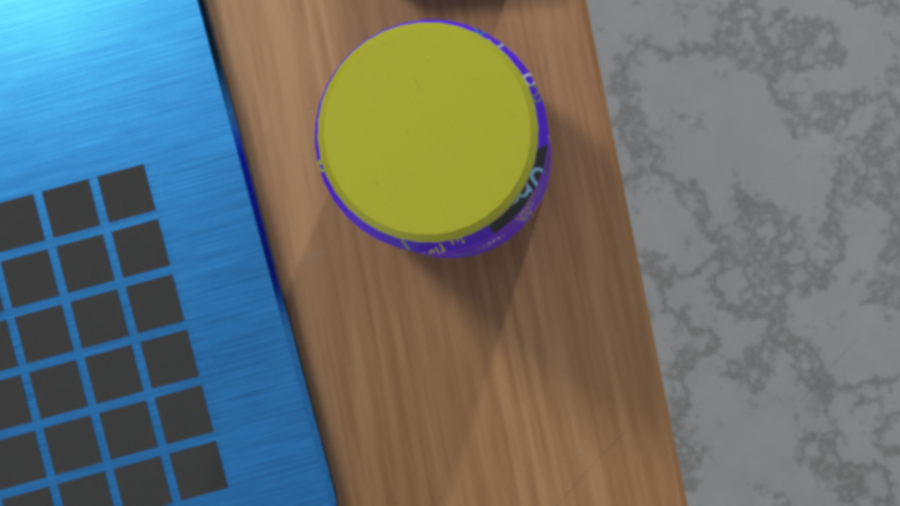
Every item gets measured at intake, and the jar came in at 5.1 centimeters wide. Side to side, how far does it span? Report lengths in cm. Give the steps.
Actual size ~ 5.1 cm (from the question)
No estimate is needed, so the answer is 5.1 cm.
